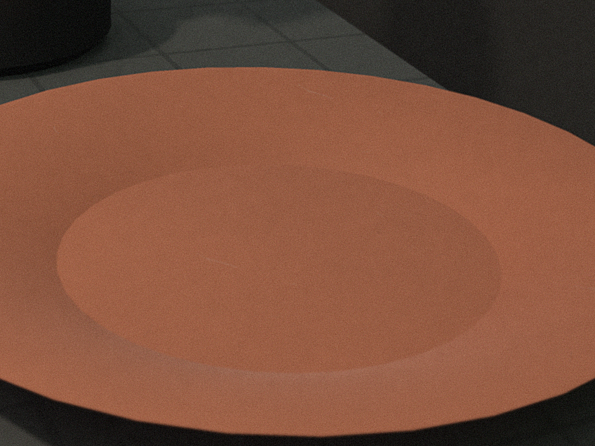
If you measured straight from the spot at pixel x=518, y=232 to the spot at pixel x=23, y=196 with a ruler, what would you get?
Close to 0.106 metres.
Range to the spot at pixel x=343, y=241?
Looks like 0.295 metres.
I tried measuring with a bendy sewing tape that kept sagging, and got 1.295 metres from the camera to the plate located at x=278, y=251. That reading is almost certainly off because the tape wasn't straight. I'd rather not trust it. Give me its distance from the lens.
I'd estimate 0.29 metres.
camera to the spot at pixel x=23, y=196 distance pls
Roughly 0.296 metres from the viewpoint.
